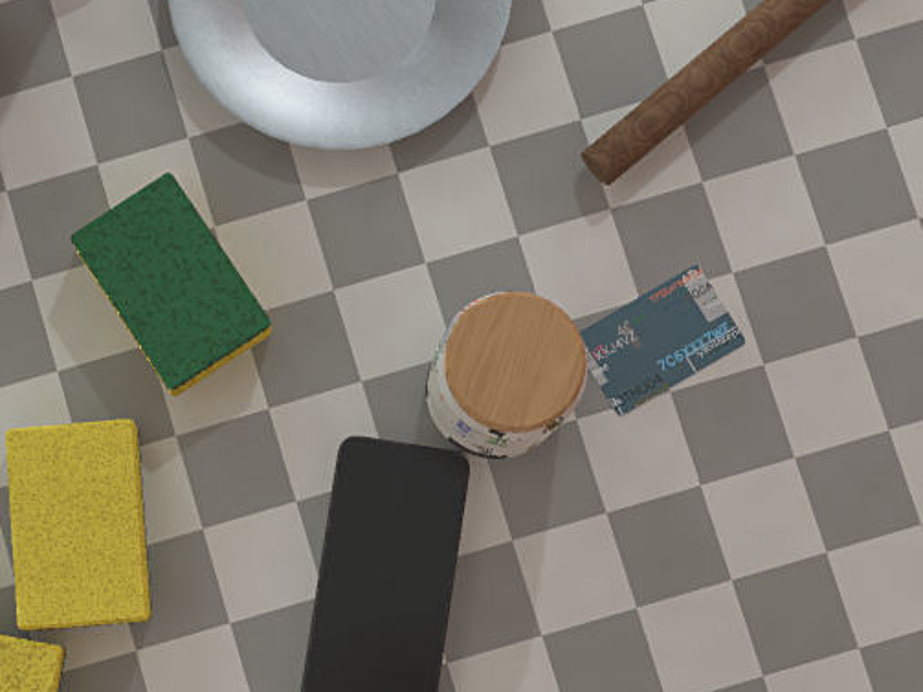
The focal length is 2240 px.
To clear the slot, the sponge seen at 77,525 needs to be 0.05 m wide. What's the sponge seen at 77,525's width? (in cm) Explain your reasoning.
Distance from the camera ≈ 126.4 cm
Edge pixels: (12, 530), (144, 520)
Apparent span = √((144 - 12)² + (530 - 520)²) = 132 px
True span = distance from the camera × apparent span / focal length = 126.4 × 132 / 2240 = 7.4 cm
